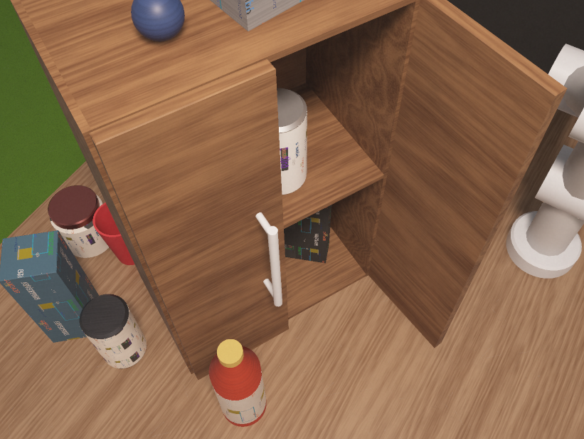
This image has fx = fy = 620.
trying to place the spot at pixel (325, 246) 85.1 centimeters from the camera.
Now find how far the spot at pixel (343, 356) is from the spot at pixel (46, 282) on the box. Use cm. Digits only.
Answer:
43
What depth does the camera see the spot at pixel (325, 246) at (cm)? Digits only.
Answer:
95.6
